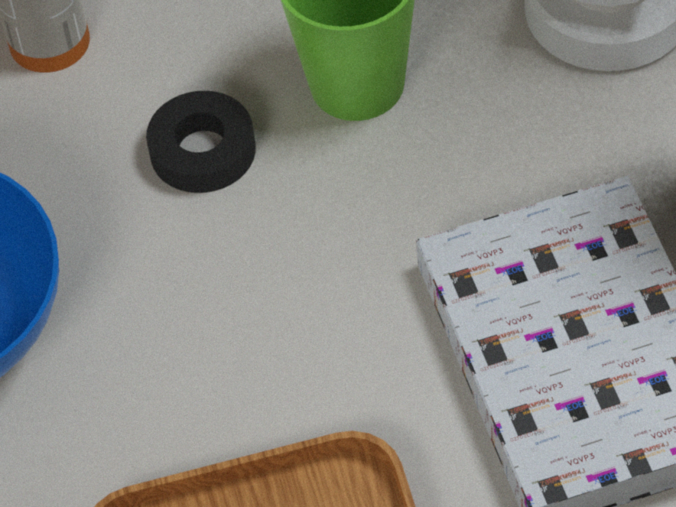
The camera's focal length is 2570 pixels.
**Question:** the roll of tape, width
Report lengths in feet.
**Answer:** 0.2 ft.

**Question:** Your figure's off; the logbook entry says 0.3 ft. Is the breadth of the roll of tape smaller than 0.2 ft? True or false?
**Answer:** False.

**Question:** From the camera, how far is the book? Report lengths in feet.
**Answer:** 6.8 ft.

